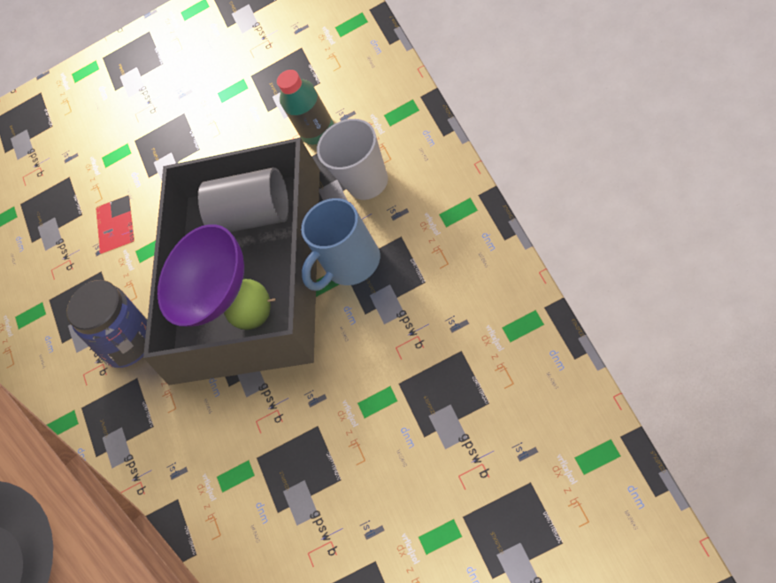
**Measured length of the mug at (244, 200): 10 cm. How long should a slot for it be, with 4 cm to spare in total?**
That would be 14 cm.

